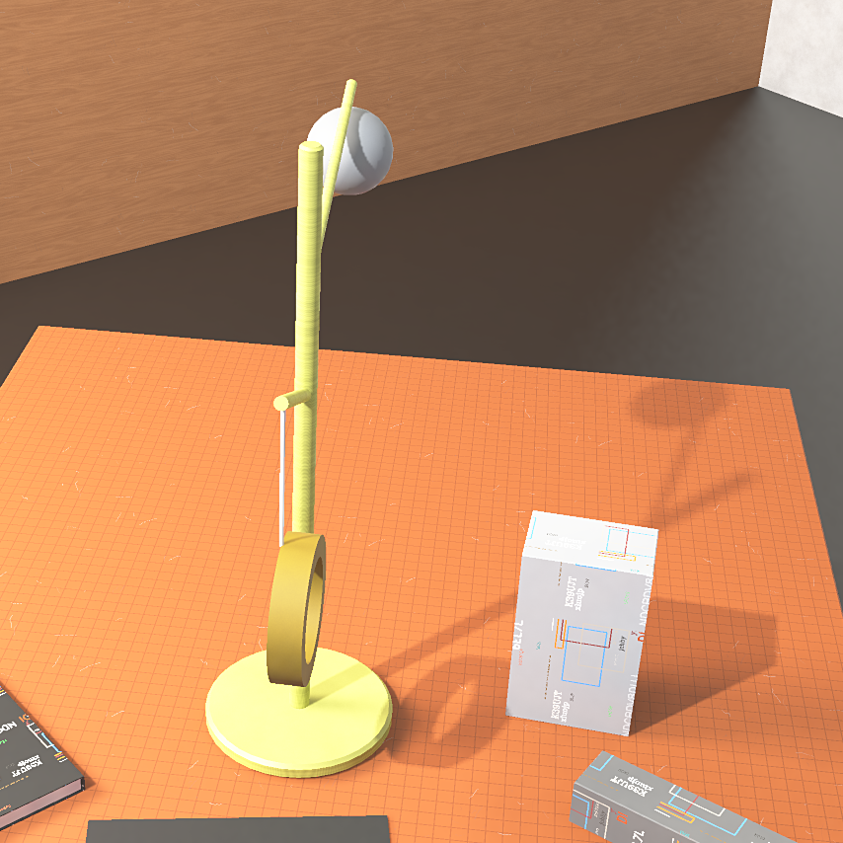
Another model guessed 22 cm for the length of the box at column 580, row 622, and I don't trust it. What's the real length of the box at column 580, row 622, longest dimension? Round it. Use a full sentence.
The longest visible dimension of the box at column 580, row 622 is 17 cm.
